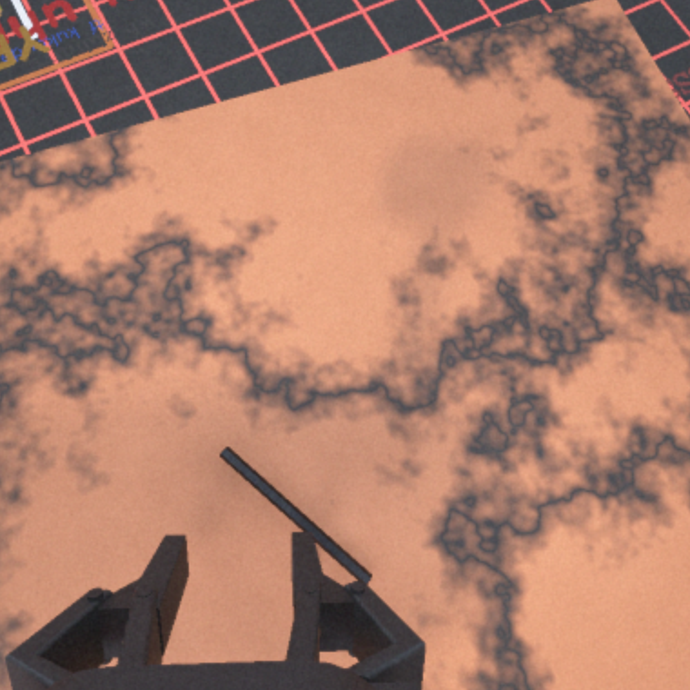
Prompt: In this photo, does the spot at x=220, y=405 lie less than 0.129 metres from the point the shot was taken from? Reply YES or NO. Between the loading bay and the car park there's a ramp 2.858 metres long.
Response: NO

